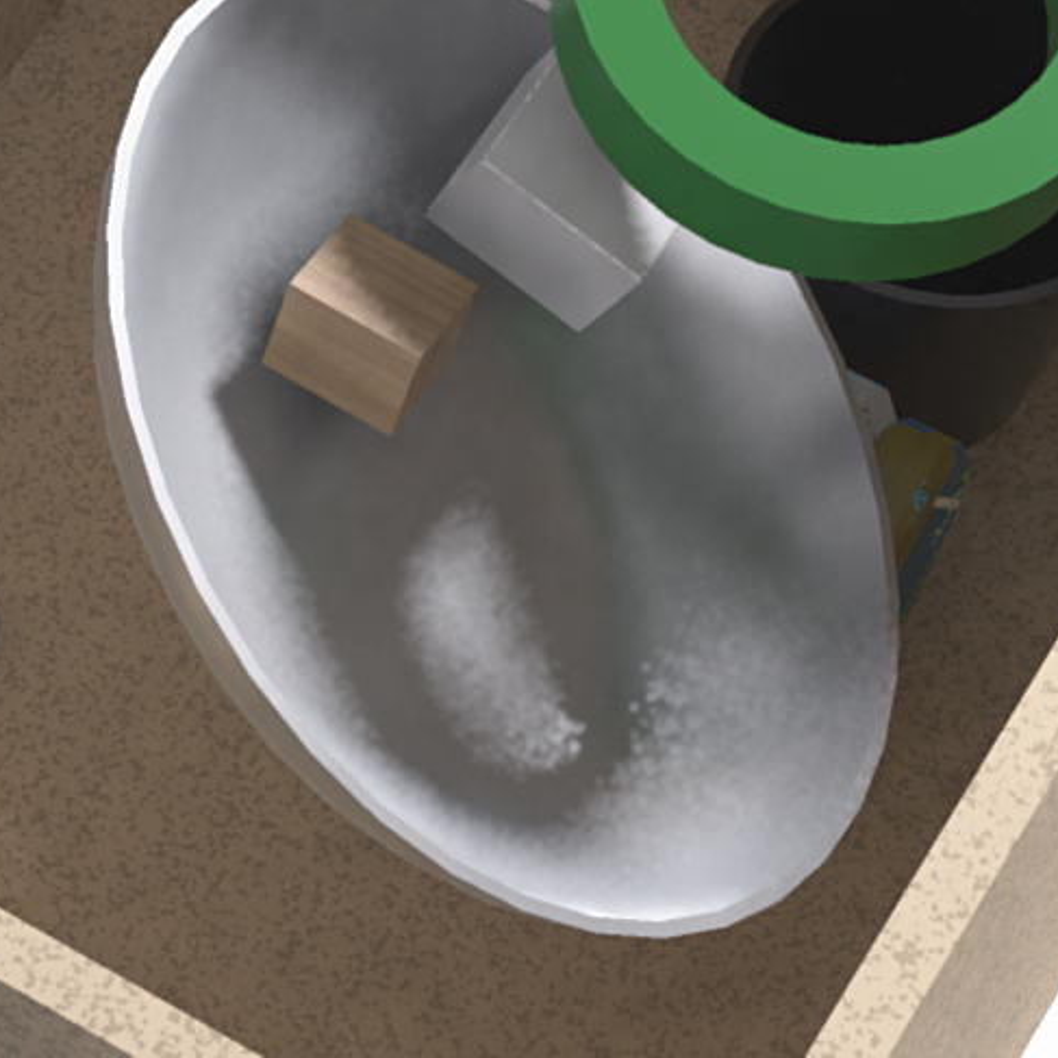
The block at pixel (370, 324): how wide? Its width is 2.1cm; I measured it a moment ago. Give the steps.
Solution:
True size ≈ 2.1 cm, as given
So the width is 2.1 cm.
